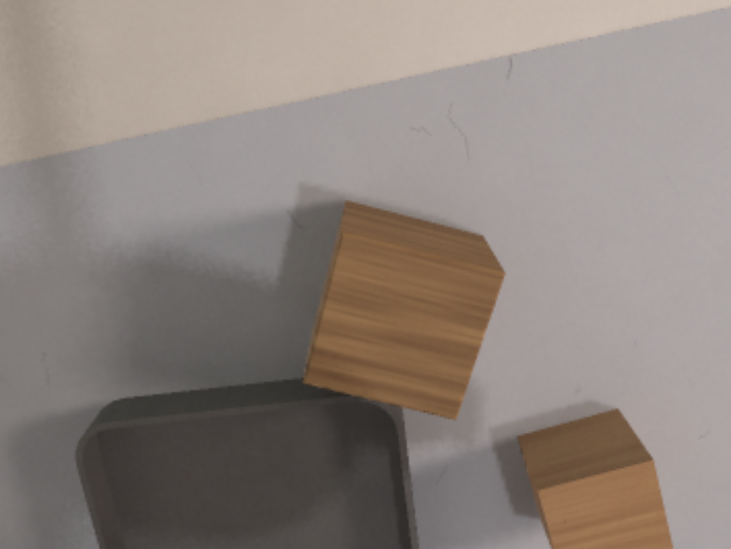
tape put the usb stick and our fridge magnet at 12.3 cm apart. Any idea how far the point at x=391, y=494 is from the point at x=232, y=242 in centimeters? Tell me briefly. That's roughly 9.2 cm.
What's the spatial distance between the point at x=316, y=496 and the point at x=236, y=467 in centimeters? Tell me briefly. Roughly 2.7 cm in a straight line.
